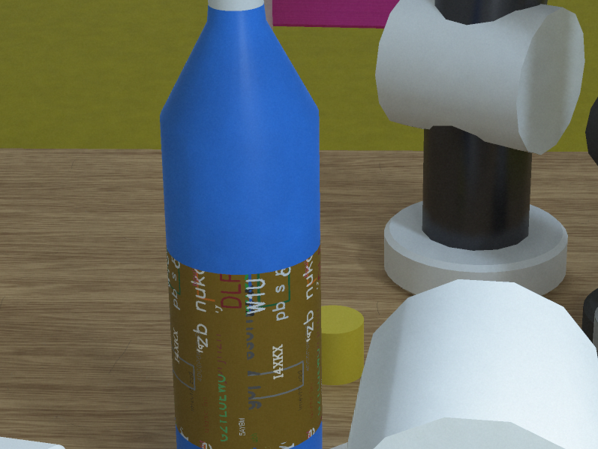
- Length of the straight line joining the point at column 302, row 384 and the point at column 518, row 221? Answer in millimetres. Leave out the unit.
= 326
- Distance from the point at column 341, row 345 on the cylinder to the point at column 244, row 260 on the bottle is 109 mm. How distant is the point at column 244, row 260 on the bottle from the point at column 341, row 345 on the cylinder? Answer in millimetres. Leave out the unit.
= 109
